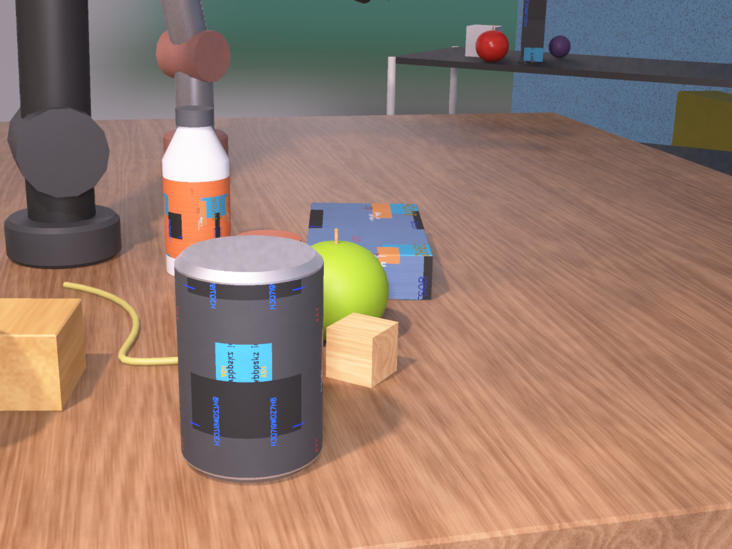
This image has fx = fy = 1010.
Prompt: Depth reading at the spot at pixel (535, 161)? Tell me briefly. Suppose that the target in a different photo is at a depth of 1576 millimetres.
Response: Roughly 1328 millimetres.

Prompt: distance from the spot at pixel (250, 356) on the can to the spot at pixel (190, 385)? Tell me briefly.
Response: That's roughly 40 millimetres.

